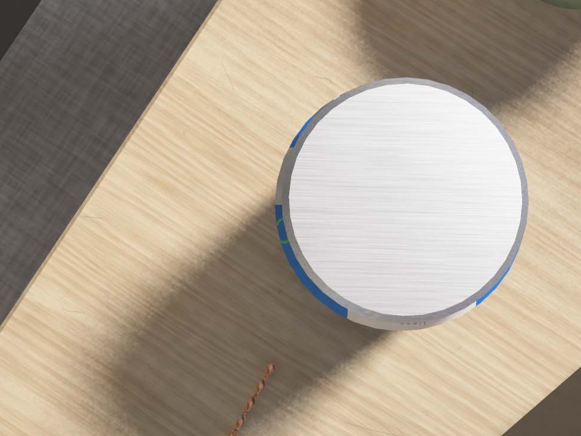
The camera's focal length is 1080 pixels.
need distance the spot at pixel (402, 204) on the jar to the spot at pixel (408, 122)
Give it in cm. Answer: 2.1 centimeters
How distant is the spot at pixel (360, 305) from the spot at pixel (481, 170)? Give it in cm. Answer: It's about 4.6 centimeters.
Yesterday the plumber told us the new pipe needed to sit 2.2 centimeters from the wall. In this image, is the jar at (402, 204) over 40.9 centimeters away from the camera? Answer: No
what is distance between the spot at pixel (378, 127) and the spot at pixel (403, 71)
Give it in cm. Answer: Around 14.3 centimeters, point to point.
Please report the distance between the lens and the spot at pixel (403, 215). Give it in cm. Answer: About 27.2 centimeters from the camera.
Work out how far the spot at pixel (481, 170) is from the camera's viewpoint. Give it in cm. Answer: About 27.1 centimeters.
